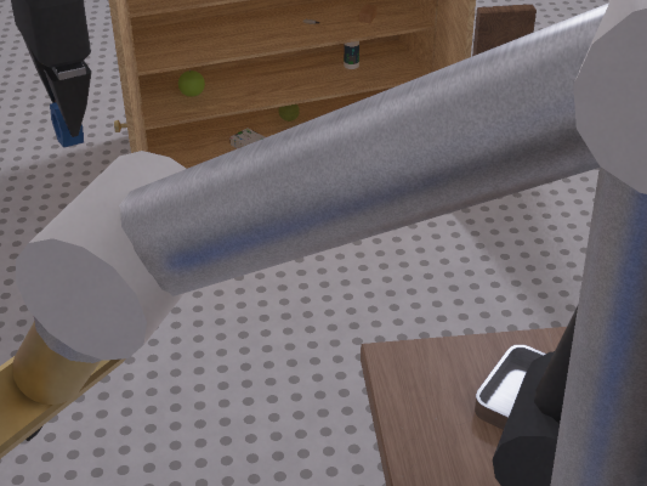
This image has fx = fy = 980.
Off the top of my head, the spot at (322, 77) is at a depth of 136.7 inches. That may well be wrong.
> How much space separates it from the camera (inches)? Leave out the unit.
106.1
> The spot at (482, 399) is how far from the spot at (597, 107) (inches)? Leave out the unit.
27.8
